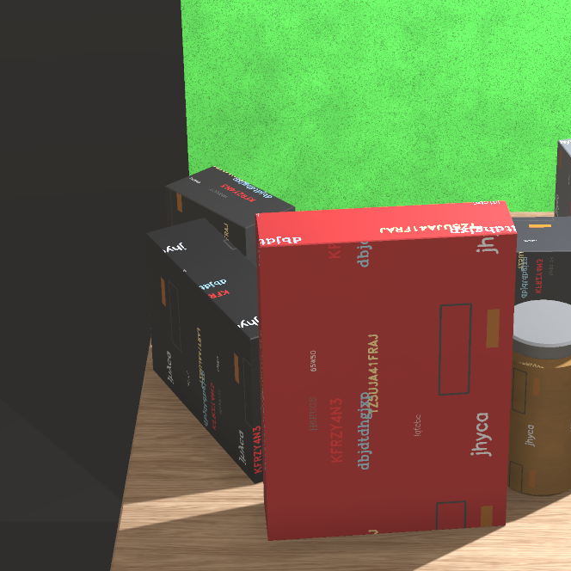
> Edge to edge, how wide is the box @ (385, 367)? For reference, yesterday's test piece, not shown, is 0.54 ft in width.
Roughly 0.7 ft
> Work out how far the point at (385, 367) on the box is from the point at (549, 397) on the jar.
Roughly 0.5 ft
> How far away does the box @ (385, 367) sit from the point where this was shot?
Roughly 5.3 ft
